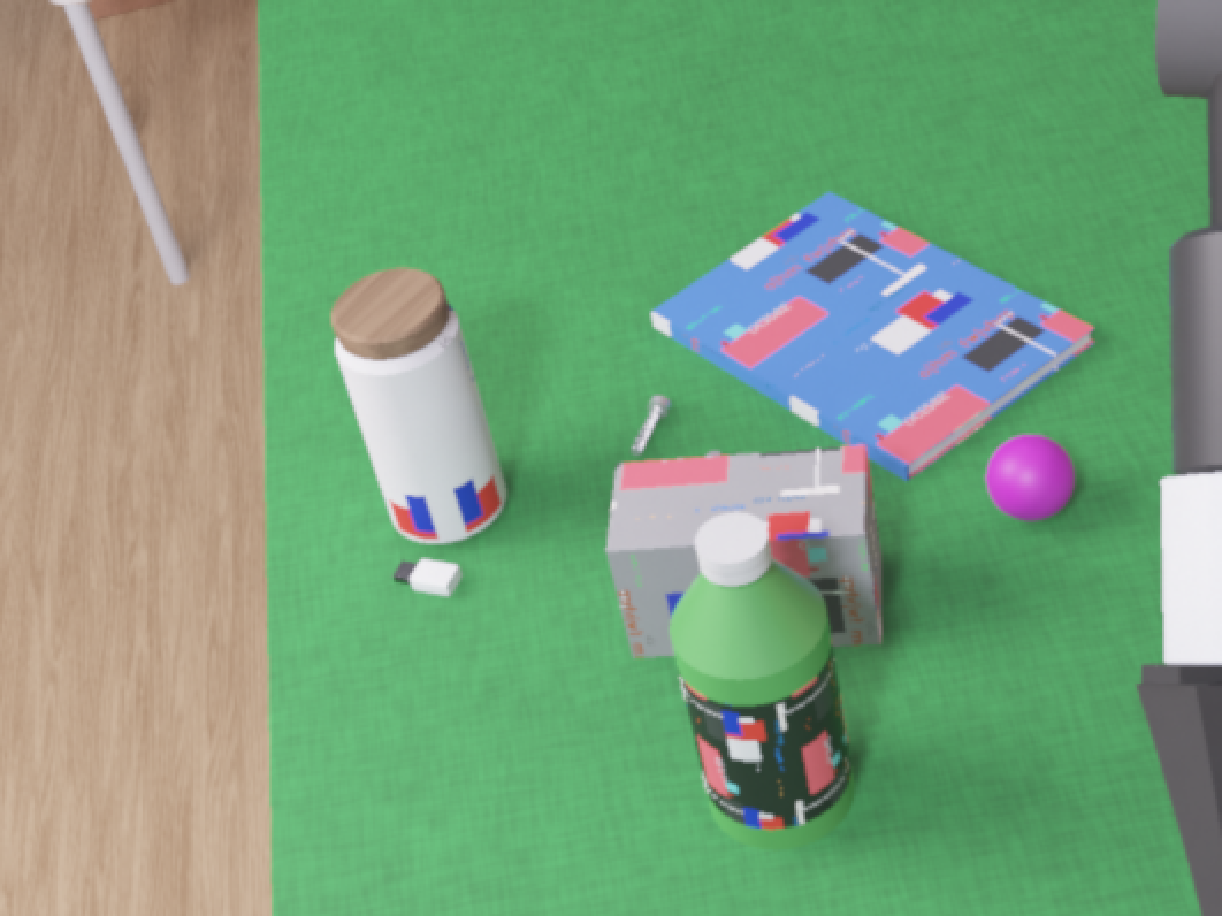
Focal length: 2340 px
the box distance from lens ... 43.2 inches.
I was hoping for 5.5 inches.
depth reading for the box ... 43.2 inches.
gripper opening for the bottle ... 2.5 inches.
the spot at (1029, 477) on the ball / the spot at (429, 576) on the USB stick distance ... 12.2 inches.
